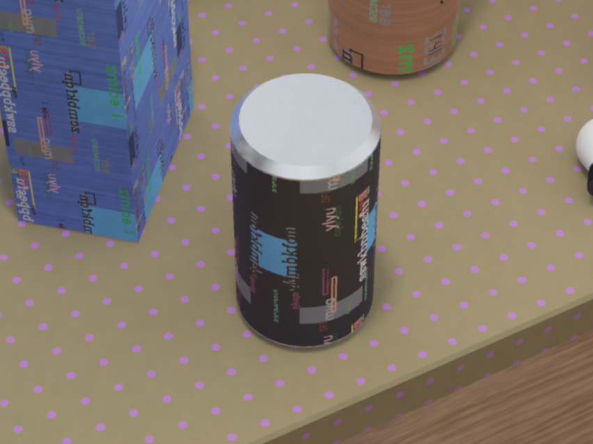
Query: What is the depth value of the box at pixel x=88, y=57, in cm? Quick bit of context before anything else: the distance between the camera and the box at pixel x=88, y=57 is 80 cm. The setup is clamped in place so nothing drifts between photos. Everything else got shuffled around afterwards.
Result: 80 cm
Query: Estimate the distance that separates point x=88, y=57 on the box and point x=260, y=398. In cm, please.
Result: ~17.4 cm
